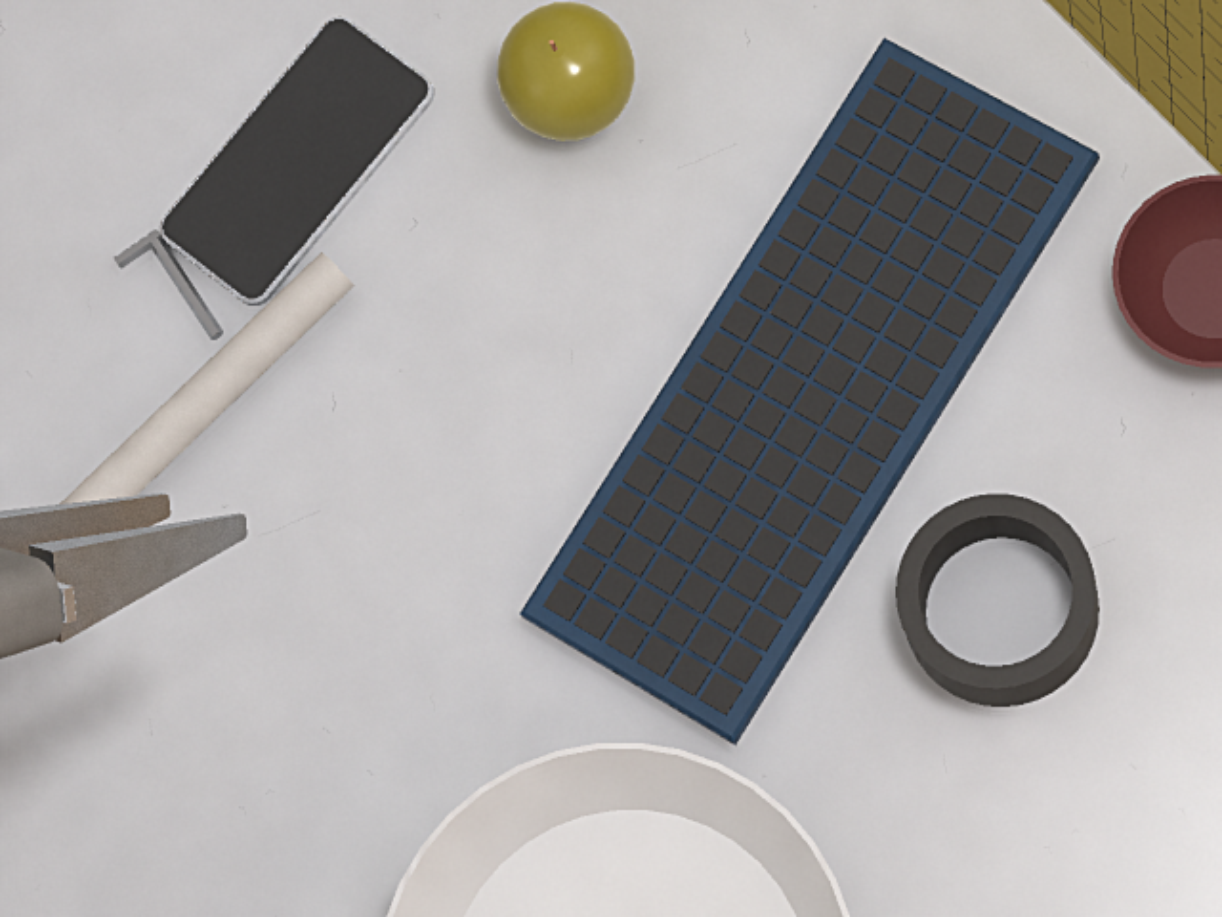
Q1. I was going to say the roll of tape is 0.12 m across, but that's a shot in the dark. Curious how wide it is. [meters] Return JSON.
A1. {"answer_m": 0.1}

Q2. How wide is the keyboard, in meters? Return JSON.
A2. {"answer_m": 0.13}

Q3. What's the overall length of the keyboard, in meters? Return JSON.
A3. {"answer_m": 0.36}

